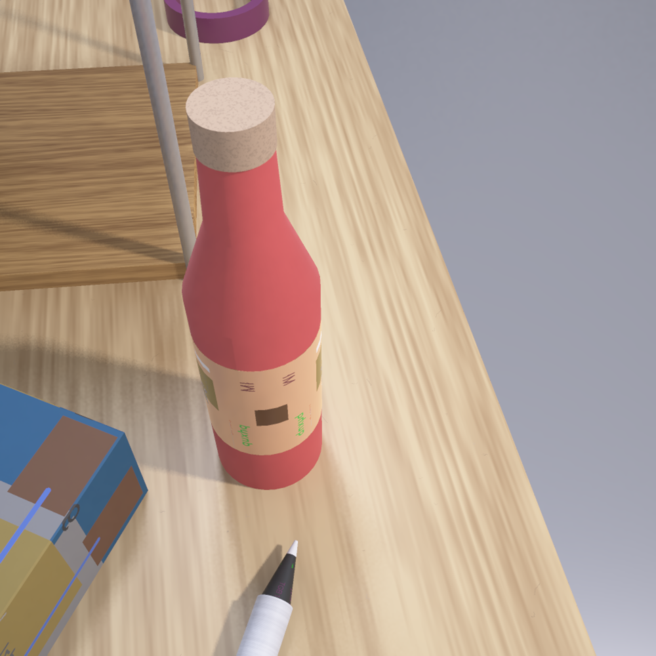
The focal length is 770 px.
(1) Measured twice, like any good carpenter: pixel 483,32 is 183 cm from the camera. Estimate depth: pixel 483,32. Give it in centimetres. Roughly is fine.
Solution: 183 cm.
